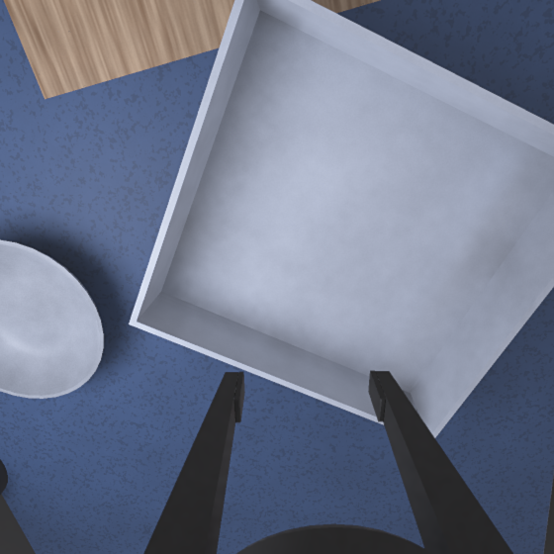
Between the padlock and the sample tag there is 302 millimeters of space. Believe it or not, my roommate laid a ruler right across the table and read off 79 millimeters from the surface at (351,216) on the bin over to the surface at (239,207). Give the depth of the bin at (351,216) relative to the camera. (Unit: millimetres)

271 millimeters

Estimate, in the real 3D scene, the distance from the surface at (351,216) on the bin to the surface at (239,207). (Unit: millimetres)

79 millimeters

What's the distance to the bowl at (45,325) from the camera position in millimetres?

316 millimeters

